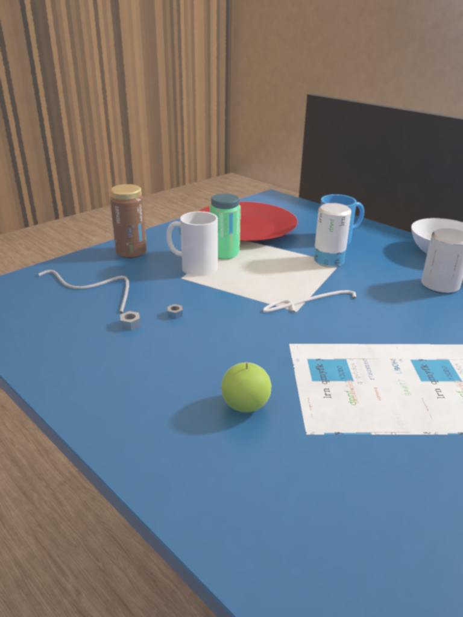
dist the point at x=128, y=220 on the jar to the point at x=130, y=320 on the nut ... 29 cm.
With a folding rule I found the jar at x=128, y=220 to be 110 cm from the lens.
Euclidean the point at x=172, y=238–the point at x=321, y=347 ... 53 cm.
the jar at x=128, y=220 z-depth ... 110 cm.
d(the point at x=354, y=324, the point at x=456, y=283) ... 25 cm.
